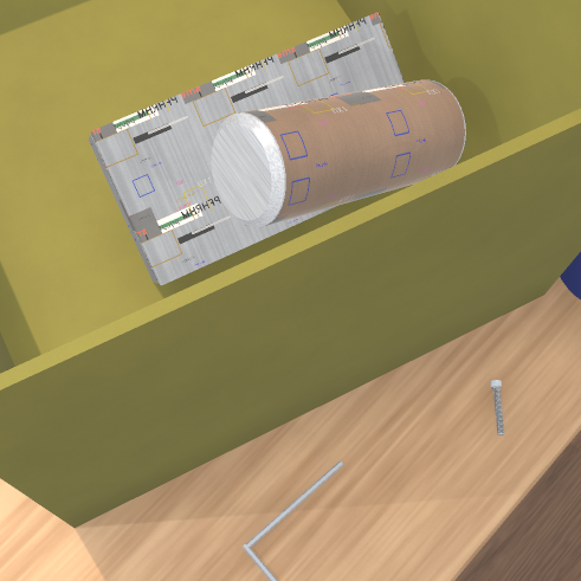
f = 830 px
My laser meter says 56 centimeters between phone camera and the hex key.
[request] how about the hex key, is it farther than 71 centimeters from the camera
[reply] No.
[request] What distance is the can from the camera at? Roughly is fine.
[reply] 48 centimeters.
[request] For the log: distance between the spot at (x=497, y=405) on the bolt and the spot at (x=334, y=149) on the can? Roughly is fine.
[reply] It comes to 23 centimeters.
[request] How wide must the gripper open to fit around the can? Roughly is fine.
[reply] 6 centimeters wide.
